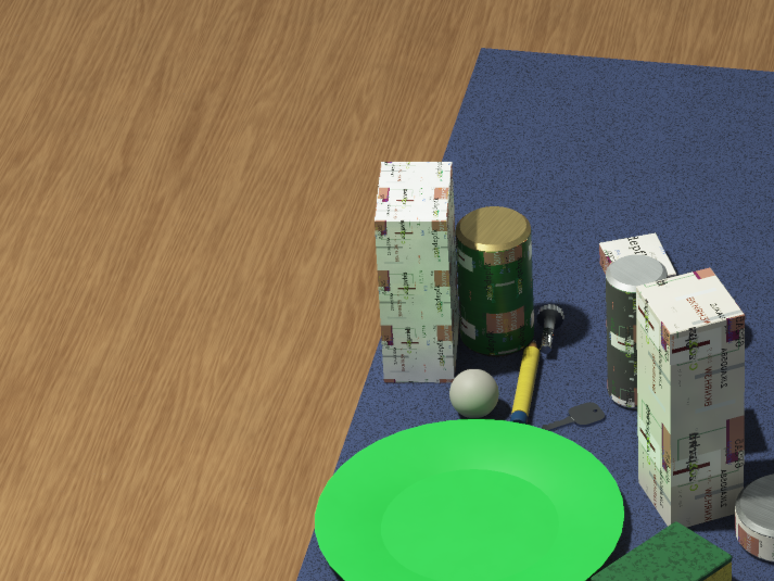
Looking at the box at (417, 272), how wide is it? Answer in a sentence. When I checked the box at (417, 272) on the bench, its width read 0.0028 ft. That 0.0028 ft doesn't fit this picture. I'd estimate 0.2 ft.
